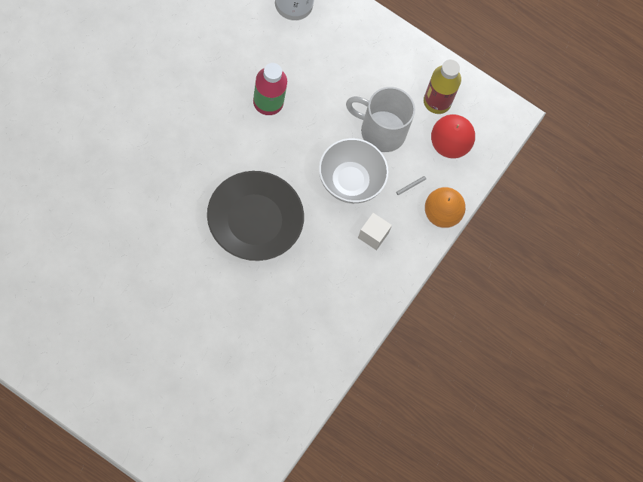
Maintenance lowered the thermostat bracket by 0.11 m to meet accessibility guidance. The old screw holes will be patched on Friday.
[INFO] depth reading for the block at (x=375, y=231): 2.3 m
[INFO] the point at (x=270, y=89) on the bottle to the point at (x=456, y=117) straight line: 0.32 m
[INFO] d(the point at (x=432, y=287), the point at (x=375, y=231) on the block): 1.06 m
